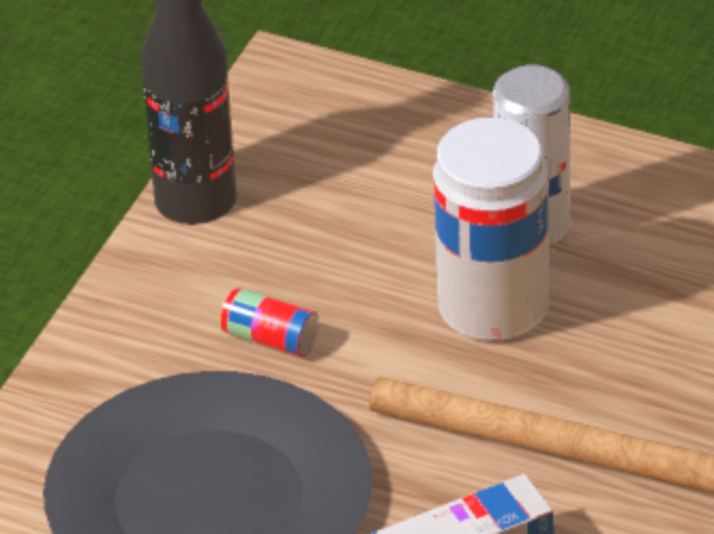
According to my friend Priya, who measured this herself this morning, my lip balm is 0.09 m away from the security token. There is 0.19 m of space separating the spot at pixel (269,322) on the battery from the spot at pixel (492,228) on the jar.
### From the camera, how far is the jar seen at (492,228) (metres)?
around 3.4 m

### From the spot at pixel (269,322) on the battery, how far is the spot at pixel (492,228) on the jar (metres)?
0.19 m

